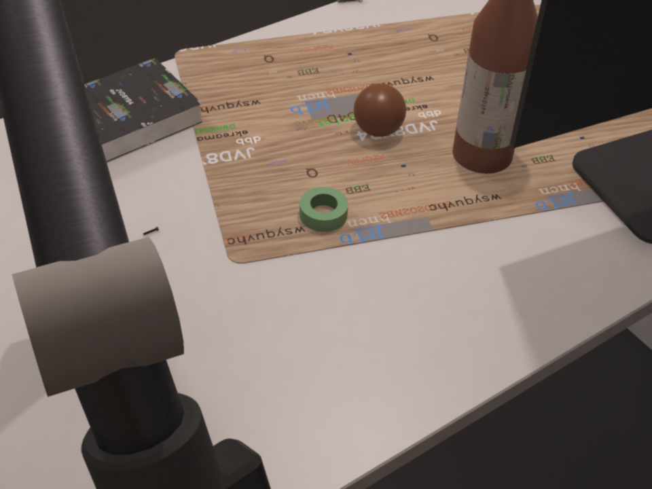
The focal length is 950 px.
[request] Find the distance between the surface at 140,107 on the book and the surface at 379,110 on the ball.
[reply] Around 30.1 centimetres.
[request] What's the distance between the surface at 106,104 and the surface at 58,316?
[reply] Roughly 79.2 centimetres in a straight line.
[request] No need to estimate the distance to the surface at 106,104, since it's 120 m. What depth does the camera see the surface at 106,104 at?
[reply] About 119.8 centimetres, going by the photo. Is 120 m a typo?
